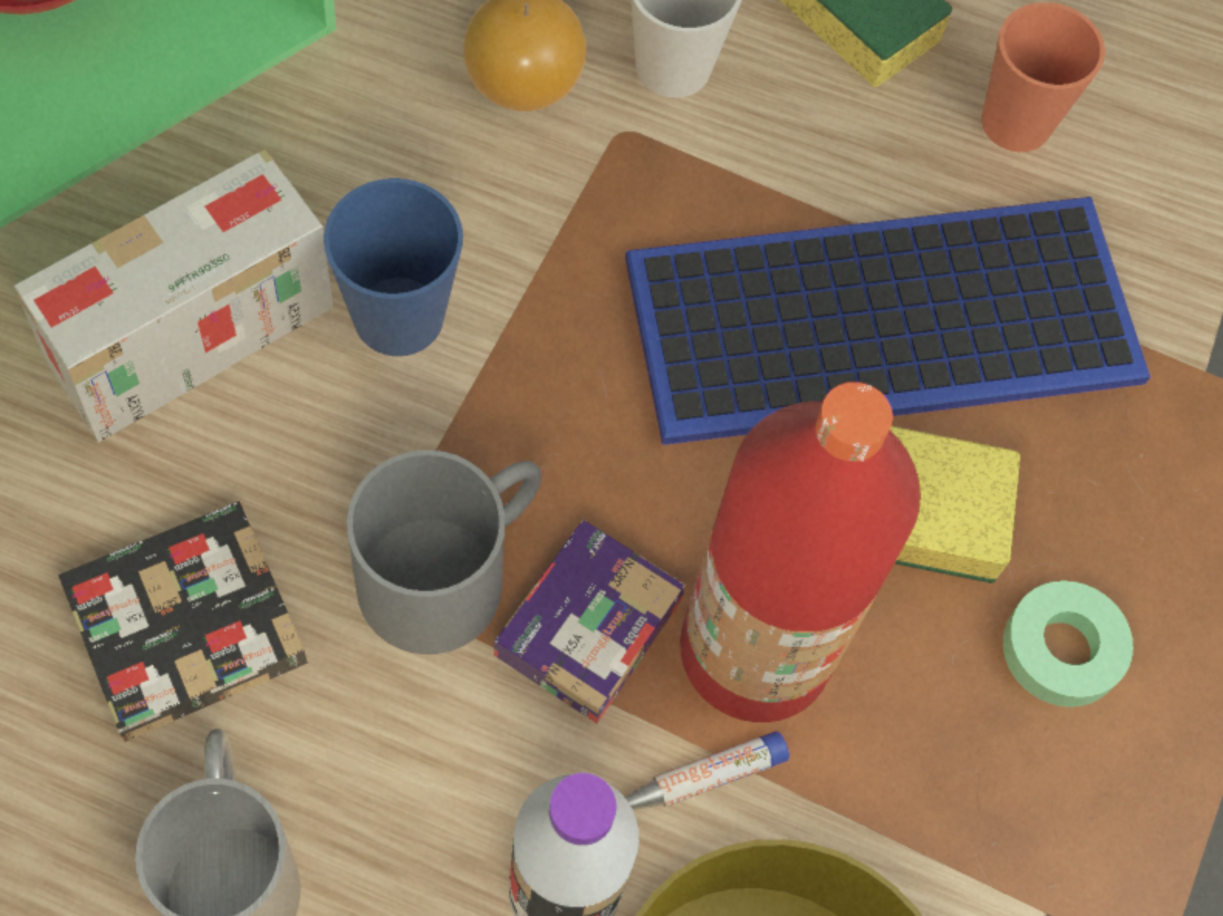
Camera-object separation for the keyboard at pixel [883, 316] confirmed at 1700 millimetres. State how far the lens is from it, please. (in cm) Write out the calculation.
Depth ~ 170.0 cm, as given
So the depth is 170.0 cm.
